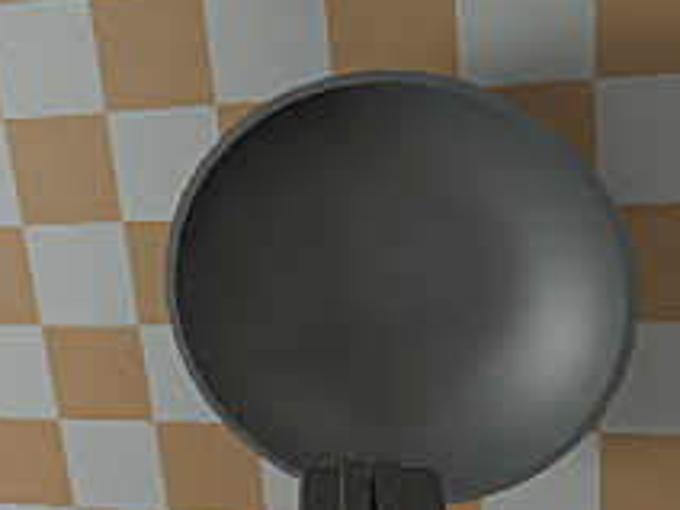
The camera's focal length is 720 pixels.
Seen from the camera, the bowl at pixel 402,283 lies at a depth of 0.222 m.
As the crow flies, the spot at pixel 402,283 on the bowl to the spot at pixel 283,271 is 0.036 m.
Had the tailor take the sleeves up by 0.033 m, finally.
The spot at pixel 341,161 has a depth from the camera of 0.209 m.
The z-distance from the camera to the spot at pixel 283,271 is 0.226 m.
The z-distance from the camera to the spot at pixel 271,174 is 0.208 m.
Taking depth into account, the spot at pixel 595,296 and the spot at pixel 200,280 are 0.109 m apart.
